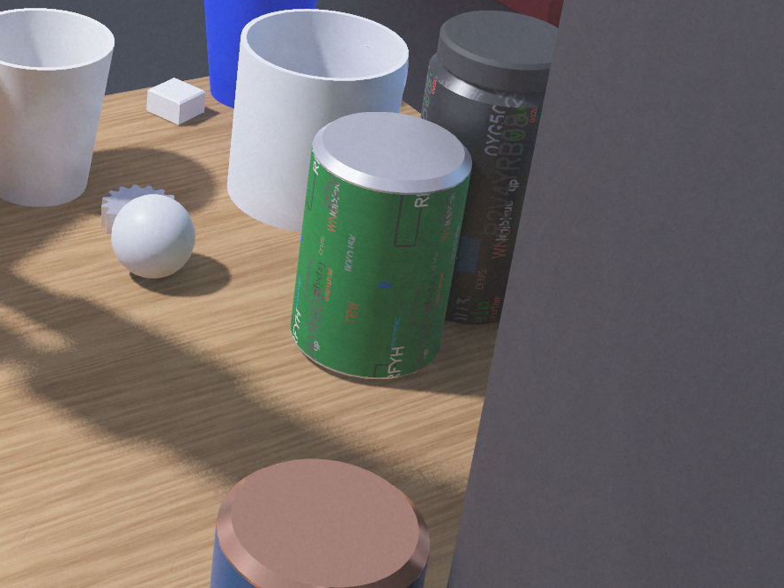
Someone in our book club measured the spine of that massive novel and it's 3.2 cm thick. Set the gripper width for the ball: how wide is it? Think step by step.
Distance from the camera ≈ 80.2 cm
Edge pixels: (112, 236), (195, 236)
Size in the image = 195 - 112 = 83 px
Focal length ≈ 1600 px
Real size = distance from the camera × size in the image / focal length = 80.2 × 83 / 1600 = 4.2 cm
